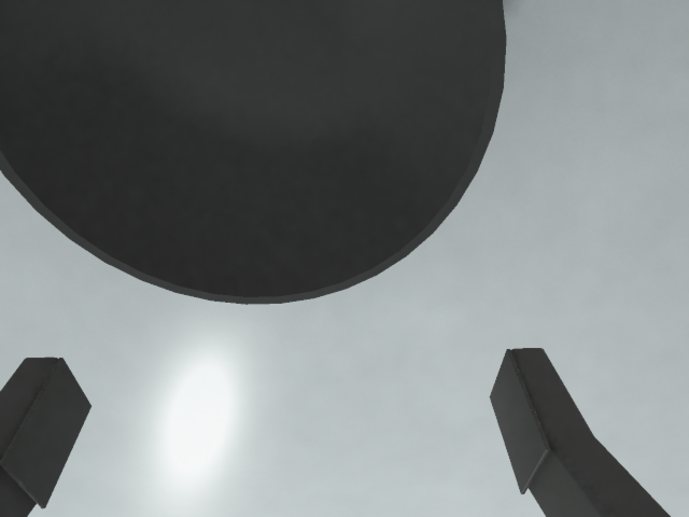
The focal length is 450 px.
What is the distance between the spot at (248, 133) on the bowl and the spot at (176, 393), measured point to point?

About 13.4 cm

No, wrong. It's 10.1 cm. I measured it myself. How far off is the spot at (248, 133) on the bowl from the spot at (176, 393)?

10.1 cm

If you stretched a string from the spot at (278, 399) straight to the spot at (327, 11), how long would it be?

About 12.5 cm

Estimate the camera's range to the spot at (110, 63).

About 8.7 cm

